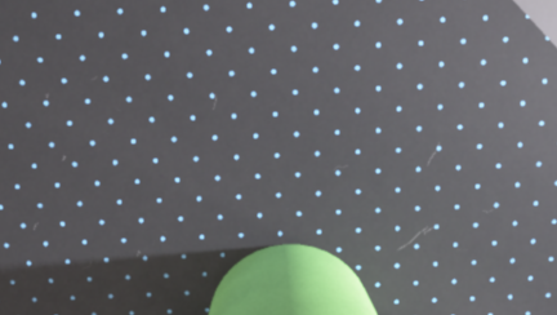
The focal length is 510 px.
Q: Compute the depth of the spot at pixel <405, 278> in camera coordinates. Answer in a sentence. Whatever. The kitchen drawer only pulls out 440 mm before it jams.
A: In camera coordinates, the spot at pixel <405, 278> has a depth of 226 mm.
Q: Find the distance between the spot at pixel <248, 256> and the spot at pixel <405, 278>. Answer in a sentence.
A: The segment joining the spot at pixel <248, 256> and the spot at pixel <405, 278> has a length of 71 mm.
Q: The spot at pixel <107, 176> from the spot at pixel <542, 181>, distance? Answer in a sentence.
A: The direct distance between the spot at pixel <107, 176> and the spot at pixel <542, 181> works out to 185 mm.
